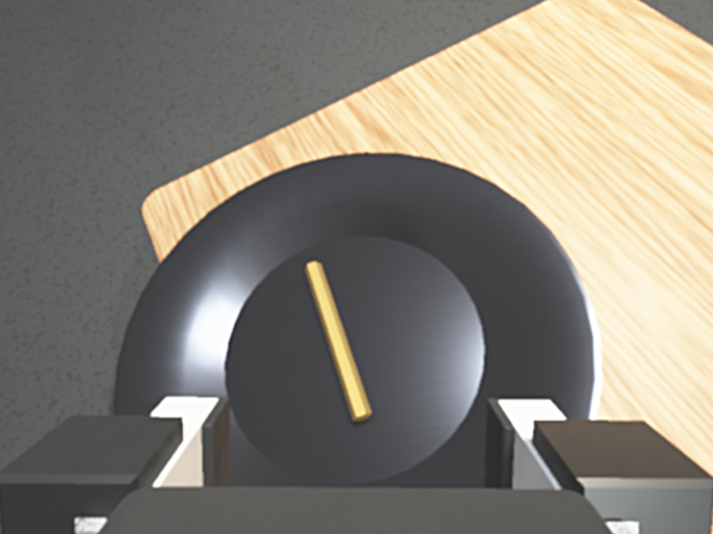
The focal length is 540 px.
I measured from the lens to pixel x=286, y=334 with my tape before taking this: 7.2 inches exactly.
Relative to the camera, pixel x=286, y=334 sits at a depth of 7.2 inches.
